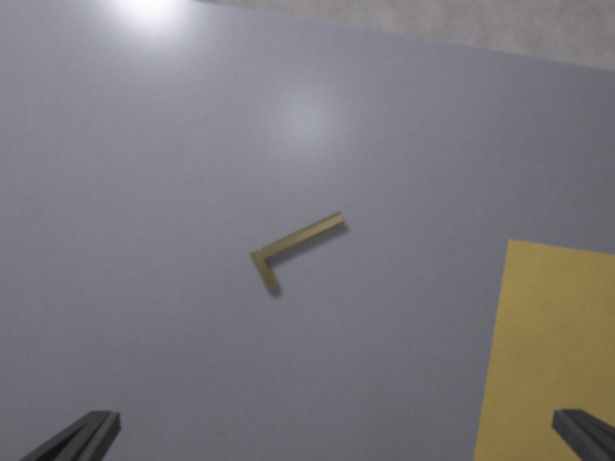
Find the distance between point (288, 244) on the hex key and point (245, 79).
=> Approximately 3.1 inches.
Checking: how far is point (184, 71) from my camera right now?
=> Depth: 7.7 inches.
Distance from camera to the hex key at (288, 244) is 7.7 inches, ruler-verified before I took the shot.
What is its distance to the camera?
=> Based on your figure, 7.7 inches.
